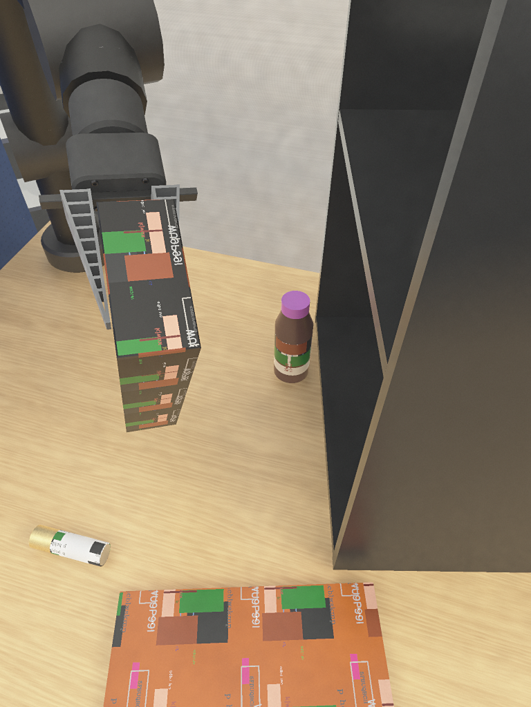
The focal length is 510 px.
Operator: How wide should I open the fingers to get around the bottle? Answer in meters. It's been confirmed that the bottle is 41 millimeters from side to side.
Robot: 0.041 m.
